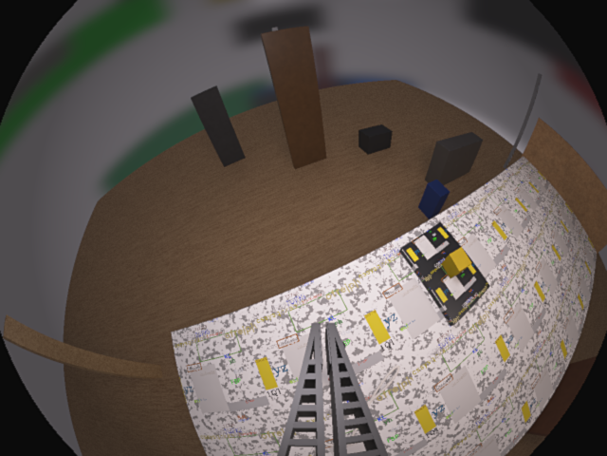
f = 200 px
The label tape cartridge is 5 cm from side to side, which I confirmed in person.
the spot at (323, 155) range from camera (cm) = 217
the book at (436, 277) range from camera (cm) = 38
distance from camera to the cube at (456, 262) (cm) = 35
